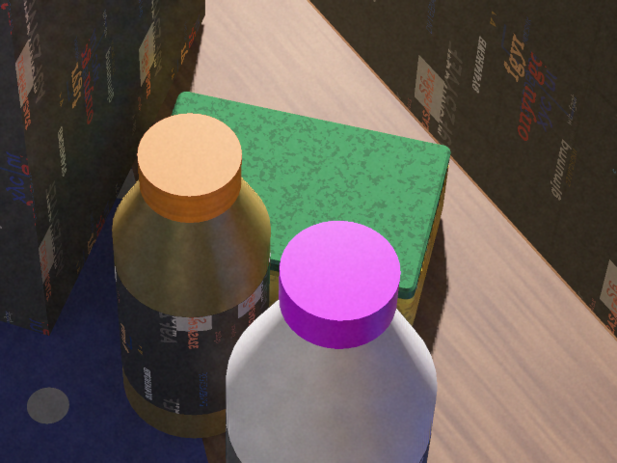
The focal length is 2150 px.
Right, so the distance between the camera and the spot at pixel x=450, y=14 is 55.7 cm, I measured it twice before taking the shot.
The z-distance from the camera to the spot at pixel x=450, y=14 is 55.7 cm.
